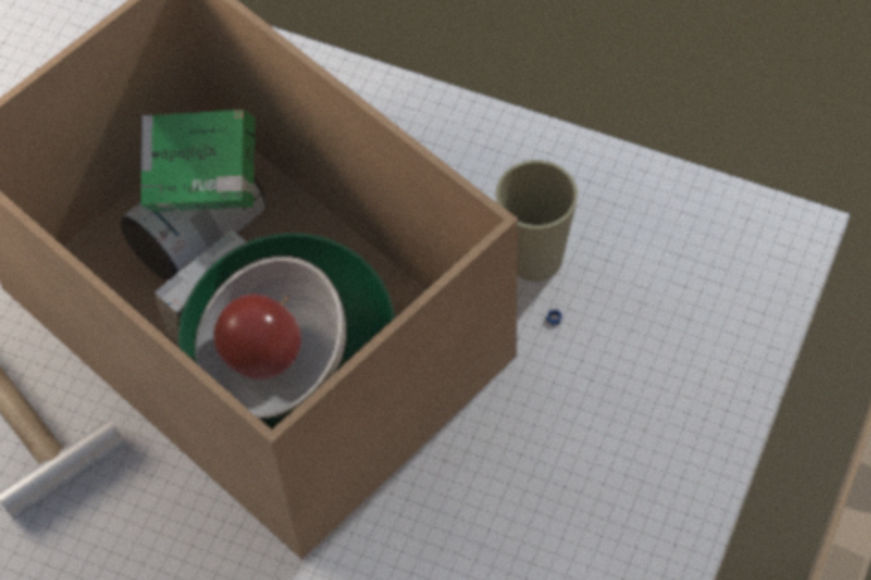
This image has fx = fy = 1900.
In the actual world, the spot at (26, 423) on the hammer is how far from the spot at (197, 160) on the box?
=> 0.26 metres.
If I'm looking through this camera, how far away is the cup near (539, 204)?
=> 1.67 metres.
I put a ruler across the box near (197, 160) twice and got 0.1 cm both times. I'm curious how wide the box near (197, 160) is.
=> That 0.1 cm doesn't fit this picture. I'd estimate 0.1 metres.
